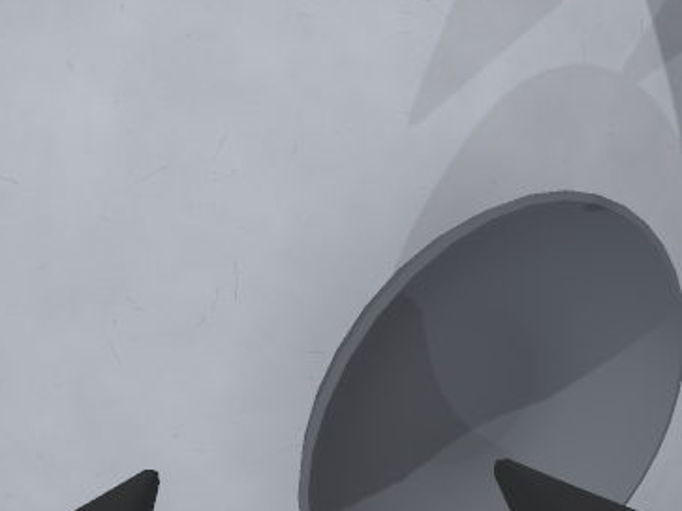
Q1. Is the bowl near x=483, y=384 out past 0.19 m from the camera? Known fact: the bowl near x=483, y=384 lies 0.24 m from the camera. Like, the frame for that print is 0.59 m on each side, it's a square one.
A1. Yes

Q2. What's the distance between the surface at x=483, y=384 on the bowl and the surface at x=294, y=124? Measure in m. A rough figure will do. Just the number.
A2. 0.14

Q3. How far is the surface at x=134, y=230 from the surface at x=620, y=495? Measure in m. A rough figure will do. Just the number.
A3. 0.25

